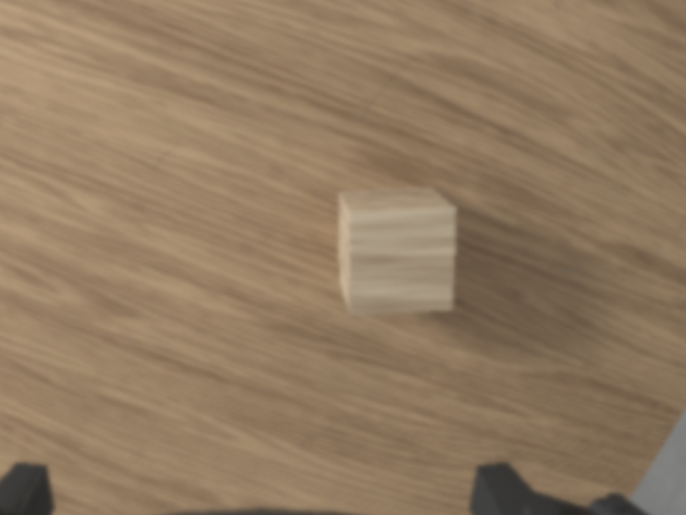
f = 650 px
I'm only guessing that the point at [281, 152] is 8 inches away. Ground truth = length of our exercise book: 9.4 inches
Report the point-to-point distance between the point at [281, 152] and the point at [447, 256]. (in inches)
3
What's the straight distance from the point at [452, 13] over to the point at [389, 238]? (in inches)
4
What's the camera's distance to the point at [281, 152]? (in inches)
10
